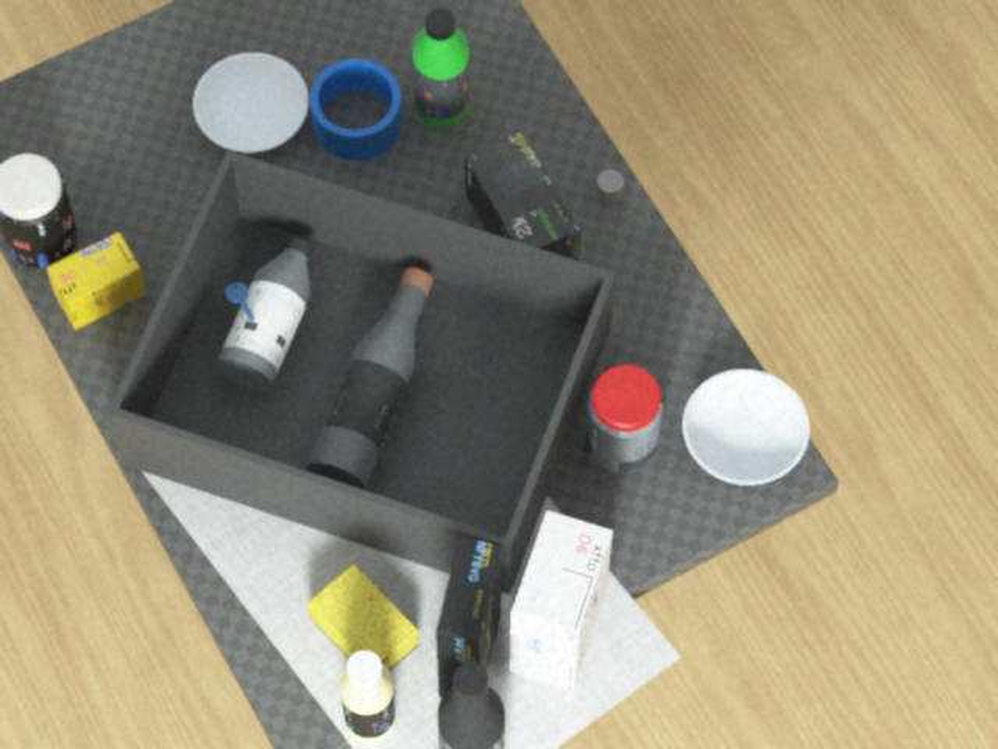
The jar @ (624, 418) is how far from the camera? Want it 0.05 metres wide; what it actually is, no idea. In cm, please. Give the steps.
Real span ≈ 6.8 cm
Edge pixels: (589, 416), (660, 421)
Span in the image = √((660 − 589)² + (421 − 416)²) = 71 px
Focal length ≈ 2820 px
Distance = focal length × real span / span in the image = 2820 × 6.8 / 71 = 270.1 cm
